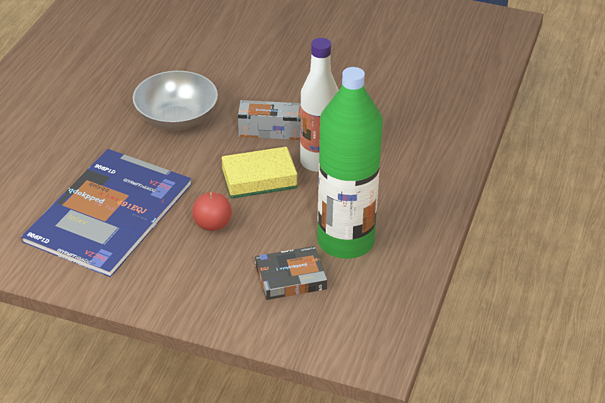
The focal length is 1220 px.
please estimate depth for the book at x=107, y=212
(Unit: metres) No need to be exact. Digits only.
1.9
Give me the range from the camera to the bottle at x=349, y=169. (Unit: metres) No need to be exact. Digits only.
1.7
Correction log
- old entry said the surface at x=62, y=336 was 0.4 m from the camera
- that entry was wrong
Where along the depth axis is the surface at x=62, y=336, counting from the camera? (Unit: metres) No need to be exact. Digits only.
2.8
